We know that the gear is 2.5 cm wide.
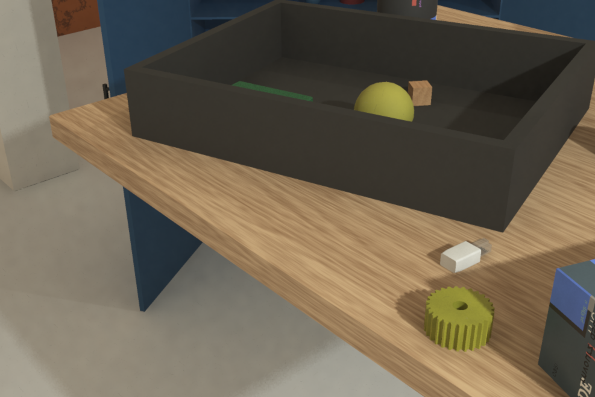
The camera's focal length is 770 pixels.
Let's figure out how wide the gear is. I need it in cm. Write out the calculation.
Real size: about 2.5 cm (as stated)
No estimate is needed, so the answer is 2.5 cm.
